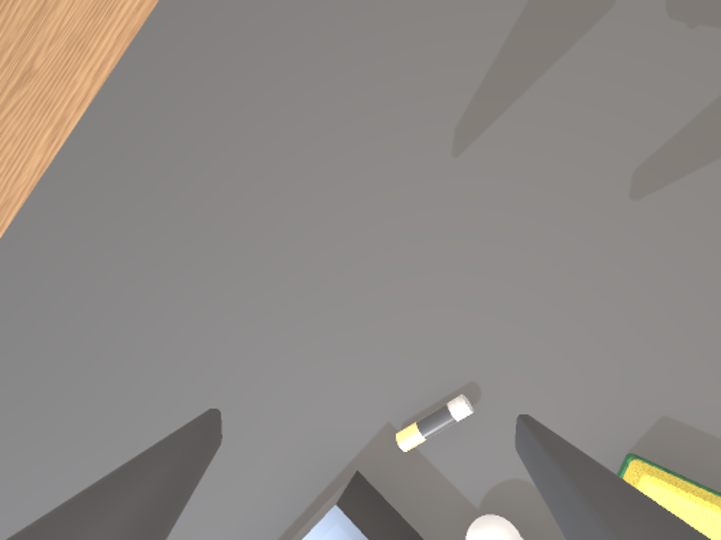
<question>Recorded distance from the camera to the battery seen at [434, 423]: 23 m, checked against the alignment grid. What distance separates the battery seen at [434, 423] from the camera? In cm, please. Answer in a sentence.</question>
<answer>That 23 m doesn't fit this picture. I'd estimate 22.8 cm.</answer>
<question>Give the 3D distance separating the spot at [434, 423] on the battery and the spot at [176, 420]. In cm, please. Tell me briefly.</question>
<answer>About 17.1 cm, straight-line.</answer>
